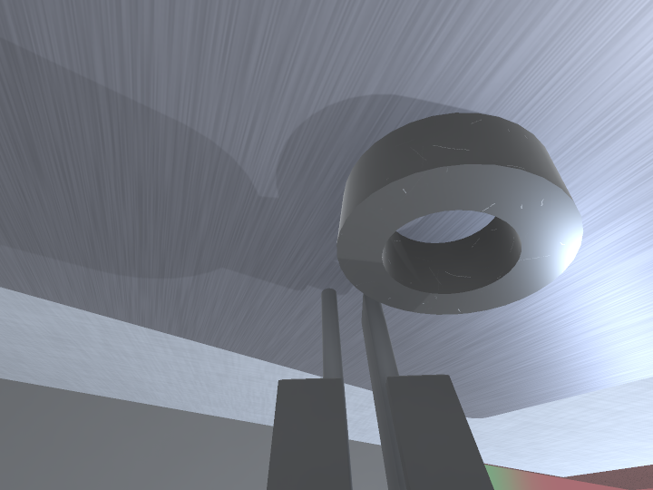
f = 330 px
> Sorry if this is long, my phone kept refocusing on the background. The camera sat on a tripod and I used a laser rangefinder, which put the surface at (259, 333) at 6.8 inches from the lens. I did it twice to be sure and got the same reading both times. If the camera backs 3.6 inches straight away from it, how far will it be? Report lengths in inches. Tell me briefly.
That comes to 10.4 inches.
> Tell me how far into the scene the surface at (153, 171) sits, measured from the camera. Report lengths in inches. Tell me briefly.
It's 3.8 inches away.
